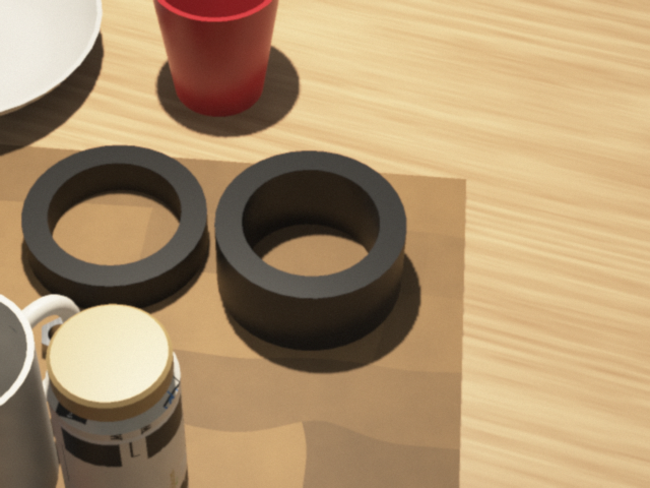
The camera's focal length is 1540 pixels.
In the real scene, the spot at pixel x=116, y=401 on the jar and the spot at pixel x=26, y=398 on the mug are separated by 5.8 centimetres, point to point.
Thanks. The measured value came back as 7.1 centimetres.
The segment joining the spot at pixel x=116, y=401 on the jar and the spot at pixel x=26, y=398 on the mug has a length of 7.1 centimetres.
